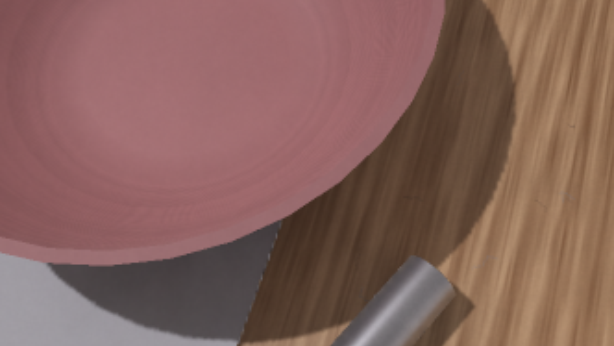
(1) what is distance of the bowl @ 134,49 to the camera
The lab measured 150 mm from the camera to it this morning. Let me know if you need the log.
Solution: 150 mm
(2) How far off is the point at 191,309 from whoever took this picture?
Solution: Approximately 127 mm
